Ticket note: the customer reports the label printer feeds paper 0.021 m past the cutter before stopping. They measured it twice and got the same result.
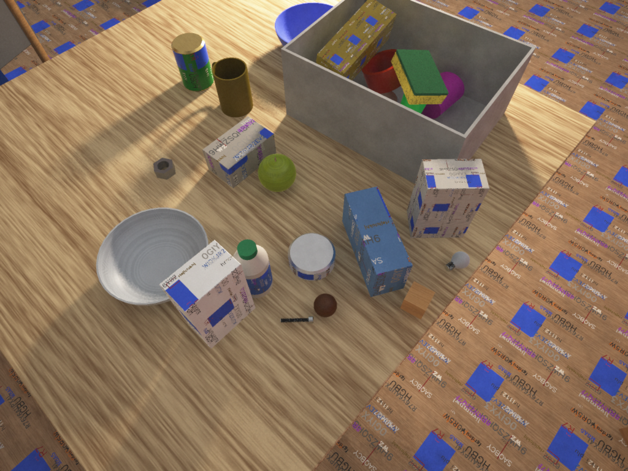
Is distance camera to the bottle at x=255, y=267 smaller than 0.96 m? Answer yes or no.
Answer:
Yes.
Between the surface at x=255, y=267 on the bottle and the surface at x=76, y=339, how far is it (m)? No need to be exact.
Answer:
0.33 m.
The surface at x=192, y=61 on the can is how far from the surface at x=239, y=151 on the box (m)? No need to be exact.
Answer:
0.27 m.
